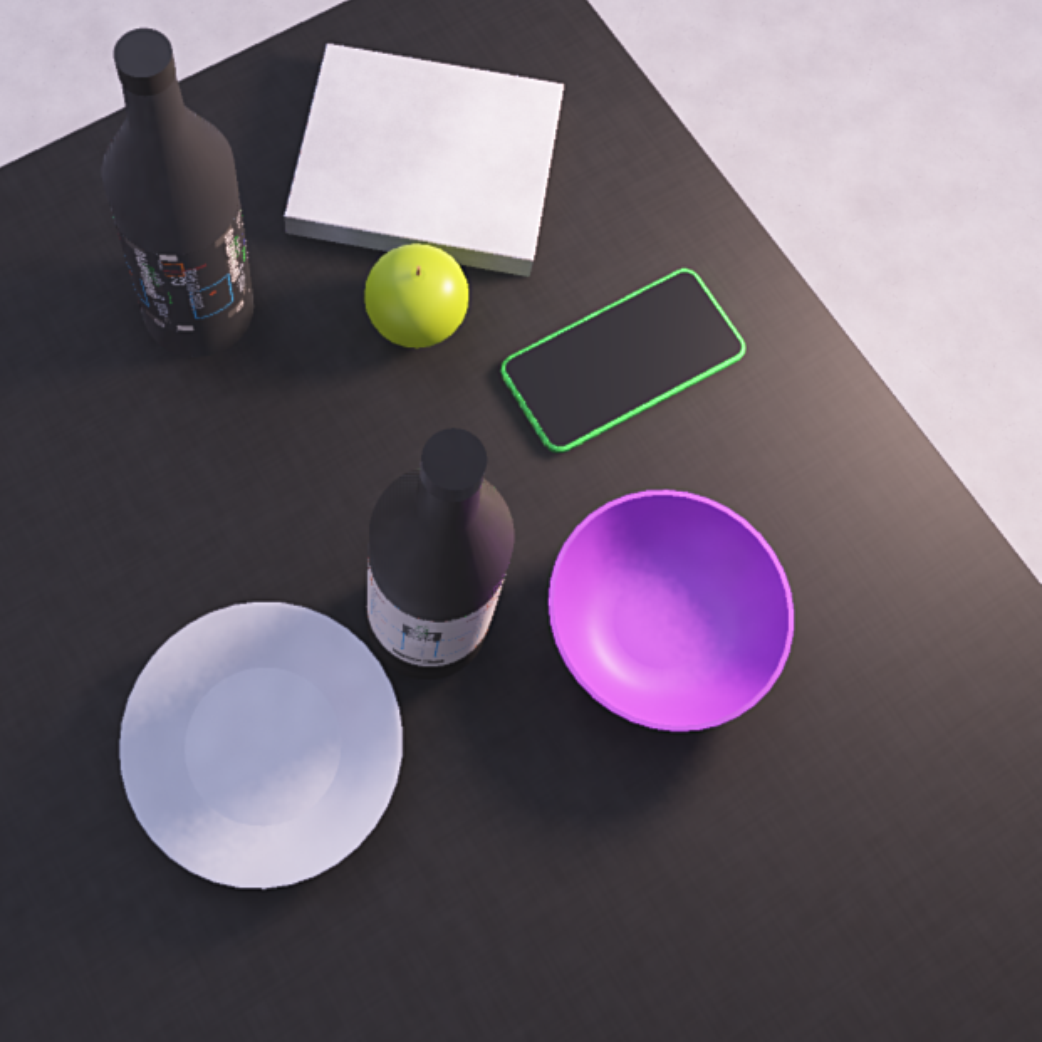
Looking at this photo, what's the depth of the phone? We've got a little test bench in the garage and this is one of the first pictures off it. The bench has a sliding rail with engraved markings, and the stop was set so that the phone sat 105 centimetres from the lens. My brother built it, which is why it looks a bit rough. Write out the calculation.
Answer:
Distance from the camera = 105.0 cm (as stated)
So the depth is 105.0 cm.
